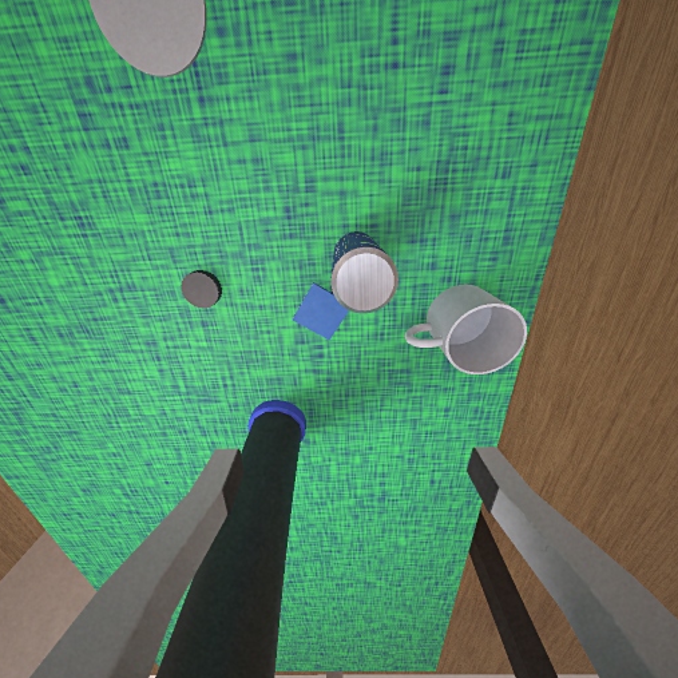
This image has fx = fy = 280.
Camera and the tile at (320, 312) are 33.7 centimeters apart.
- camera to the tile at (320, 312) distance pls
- 33.7 centimeters
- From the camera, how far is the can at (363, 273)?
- 20 centimeters
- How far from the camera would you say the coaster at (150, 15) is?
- 22.9 centimeters
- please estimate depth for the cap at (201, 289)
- 31.7 centimeters
